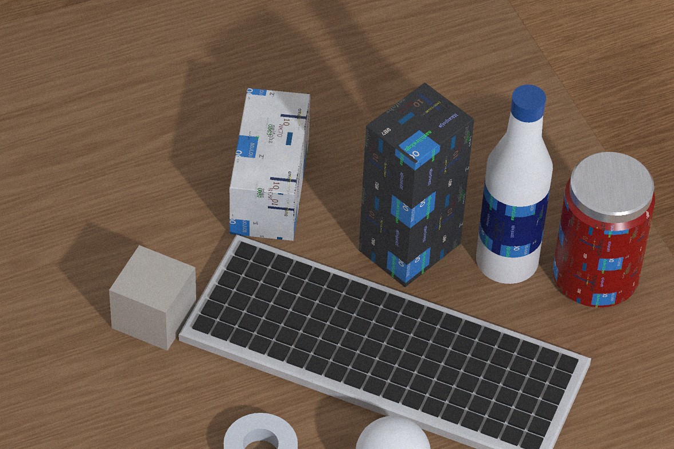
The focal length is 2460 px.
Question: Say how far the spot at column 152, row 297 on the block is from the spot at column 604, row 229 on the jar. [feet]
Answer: ~1.4 feet.

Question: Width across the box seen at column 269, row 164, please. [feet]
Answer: ~0.2 feet.

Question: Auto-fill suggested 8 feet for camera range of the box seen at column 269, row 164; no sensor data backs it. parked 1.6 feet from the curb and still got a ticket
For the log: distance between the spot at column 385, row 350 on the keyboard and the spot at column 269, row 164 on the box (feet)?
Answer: ~0.7 feet.

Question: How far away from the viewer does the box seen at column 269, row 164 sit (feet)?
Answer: ~7.6 feet.

